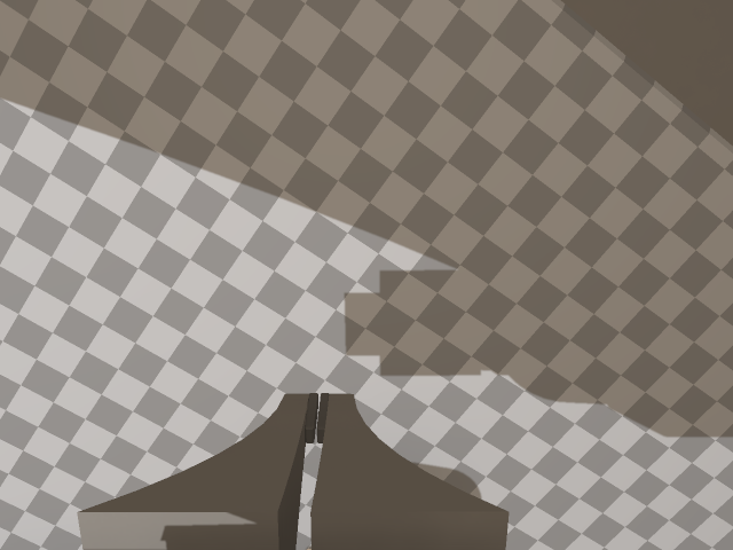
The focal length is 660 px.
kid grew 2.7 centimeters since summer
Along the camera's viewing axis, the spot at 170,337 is 22.4 centimeters out.
